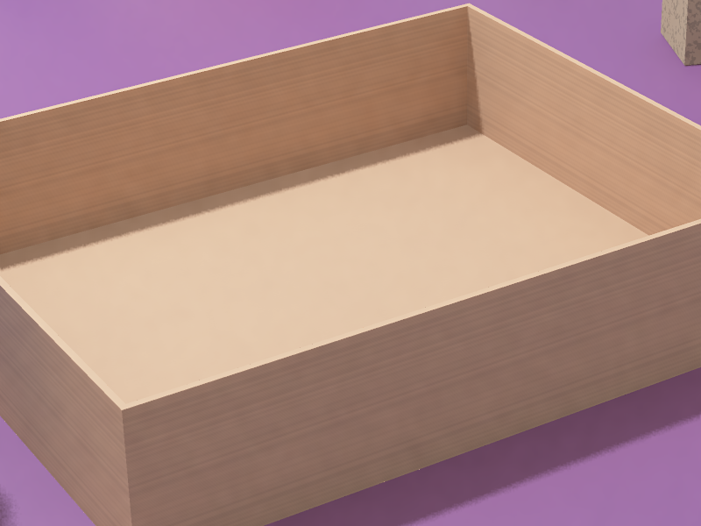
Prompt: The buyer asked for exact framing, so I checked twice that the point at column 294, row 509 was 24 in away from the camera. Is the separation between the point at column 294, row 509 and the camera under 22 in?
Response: no

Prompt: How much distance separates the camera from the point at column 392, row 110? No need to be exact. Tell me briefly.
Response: It's 32 in away.

